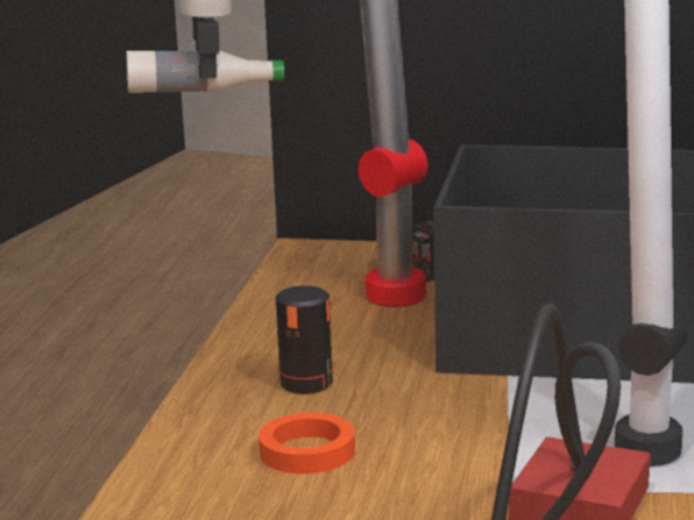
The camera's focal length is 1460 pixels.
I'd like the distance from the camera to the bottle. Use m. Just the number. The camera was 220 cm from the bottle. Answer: 2.2
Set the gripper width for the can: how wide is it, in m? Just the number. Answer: 0.06
